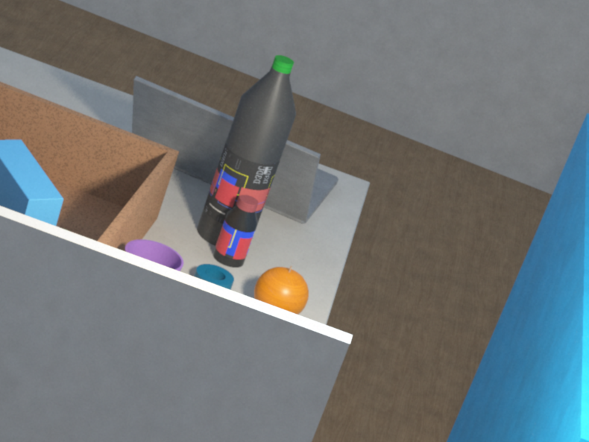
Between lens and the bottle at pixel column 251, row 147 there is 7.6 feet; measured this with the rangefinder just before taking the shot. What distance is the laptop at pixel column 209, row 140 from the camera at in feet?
Depth: 8 feet.

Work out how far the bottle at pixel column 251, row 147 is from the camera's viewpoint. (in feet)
That's 7.6 feet.

